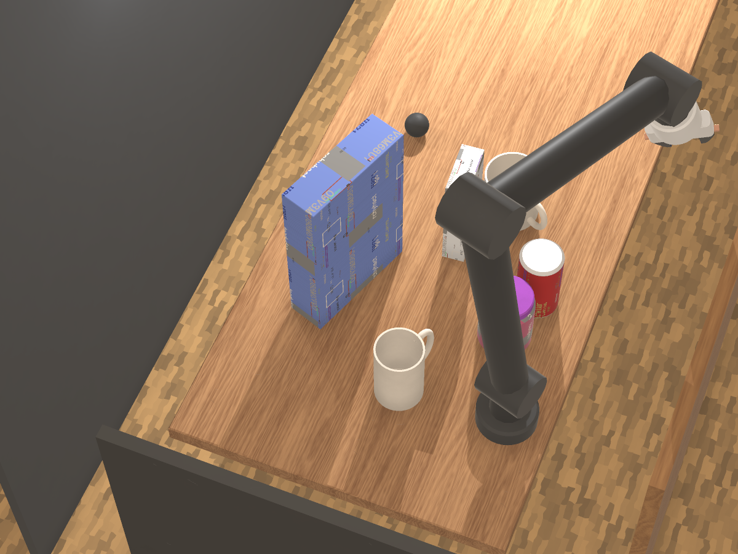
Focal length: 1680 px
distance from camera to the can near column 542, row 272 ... 2.42m.
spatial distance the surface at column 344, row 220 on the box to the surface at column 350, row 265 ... 0.12m.
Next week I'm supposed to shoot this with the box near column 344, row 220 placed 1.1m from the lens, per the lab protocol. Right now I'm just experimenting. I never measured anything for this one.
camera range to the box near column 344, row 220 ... 2.36m.
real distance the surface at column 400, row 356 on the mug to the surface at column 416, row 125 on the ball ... 0.43m.
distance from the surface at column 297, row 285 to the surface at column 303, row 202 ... 0.21m.
